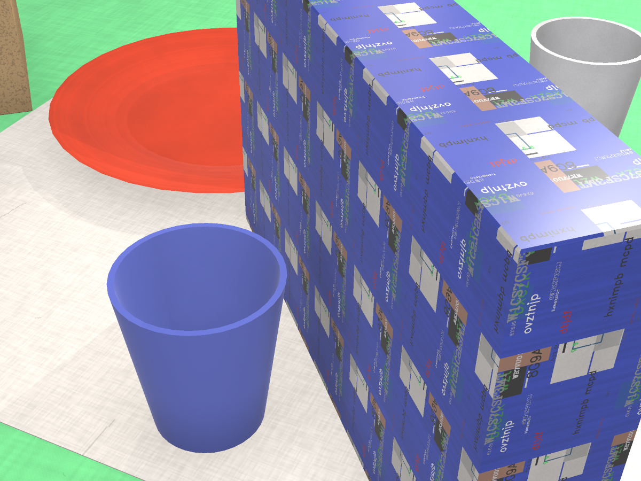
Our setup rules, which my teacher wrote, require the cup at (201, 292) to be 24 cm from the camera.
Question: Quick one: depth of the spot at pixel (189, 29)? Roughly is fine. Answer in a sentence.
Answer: The depth is 82 cm.

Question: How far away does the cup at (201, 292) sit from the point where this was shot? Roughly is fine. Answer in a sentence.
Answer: That's 44 cm.

